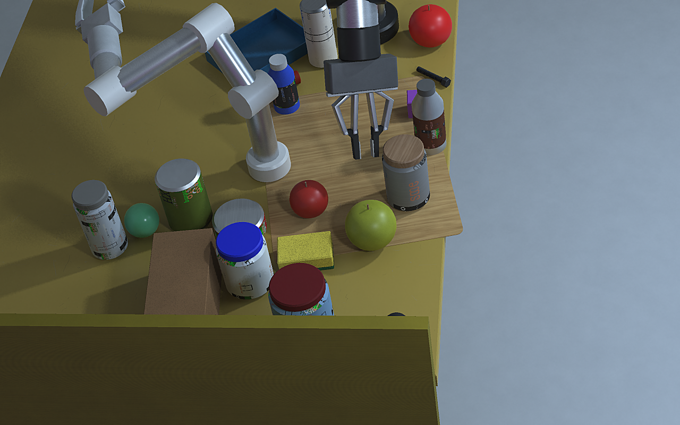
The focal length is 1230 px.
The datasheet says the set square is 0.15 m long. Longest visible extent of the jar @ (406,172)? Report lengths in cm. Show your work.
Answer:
Depth ≈ 195.8 cm
Opposite edges: (402, 134), (409, 210)
Apparent size = √((409 − 402)² + (210 − 134)²) = 76 px
Actual size = depth × apparent size / focal length = 195.8 × 76 / 1230 = 12.1 cm
